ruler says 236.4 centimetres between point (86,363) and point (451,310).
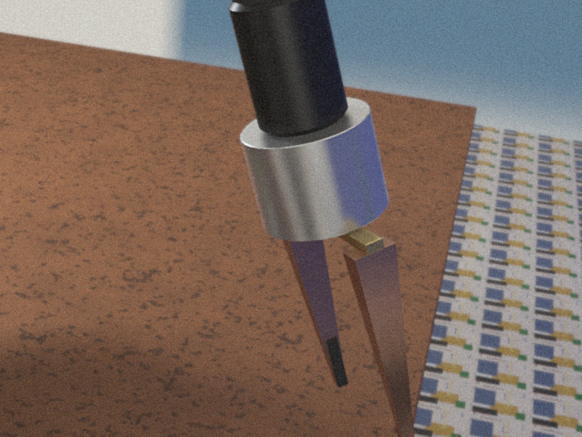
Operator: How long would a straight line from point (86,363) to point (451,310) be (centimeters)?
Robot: 236.4 cm.
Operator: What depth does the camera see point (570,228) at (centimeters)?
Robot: 409.3 cm.
